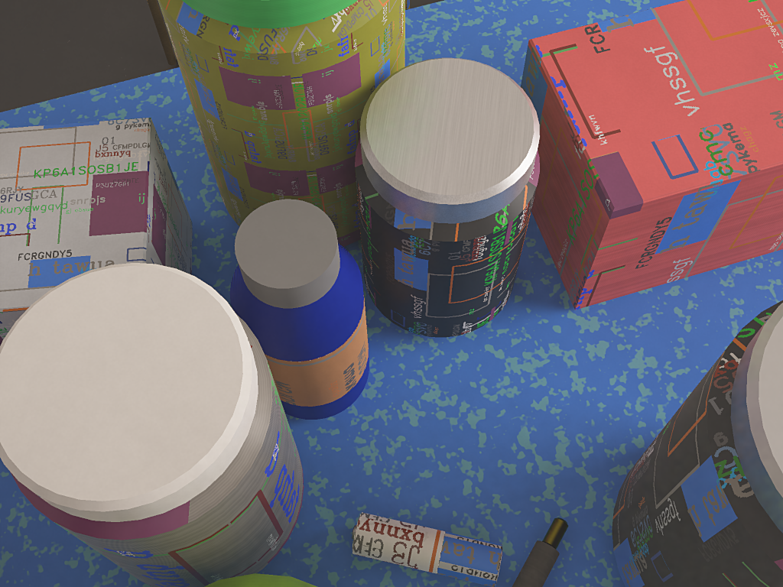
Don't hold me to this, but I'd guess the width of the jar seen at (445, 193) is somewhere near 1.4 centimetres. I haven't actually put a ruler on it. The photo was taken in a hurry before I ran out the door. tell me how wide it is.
5.7 centimetres
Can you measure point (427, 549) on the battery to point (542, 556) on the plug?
4 centimetres
